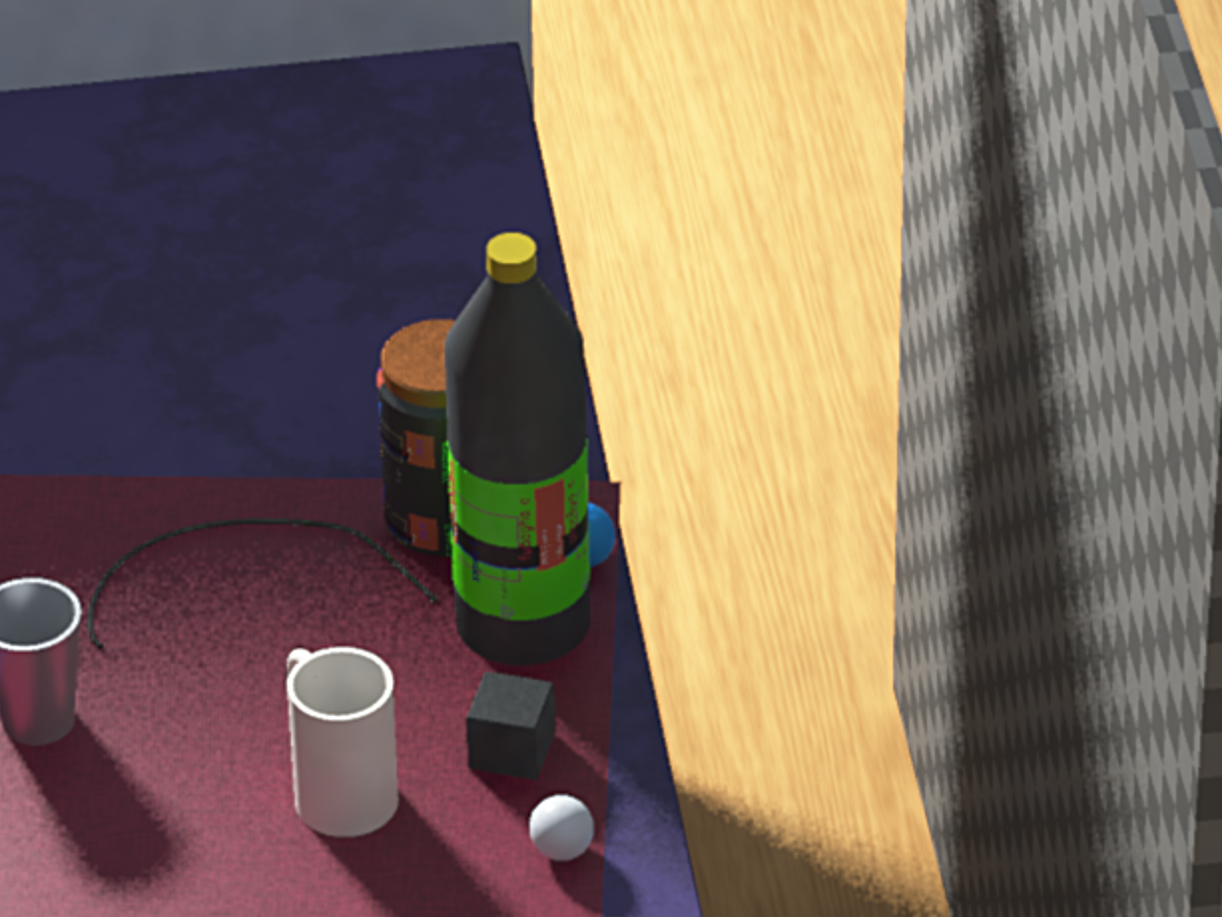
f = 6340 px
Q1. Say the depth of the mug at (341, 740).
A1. Roughly 392 centimeters.

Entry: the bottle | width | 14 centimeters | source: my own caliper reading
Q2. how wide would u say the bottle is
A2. 14 centimeters.

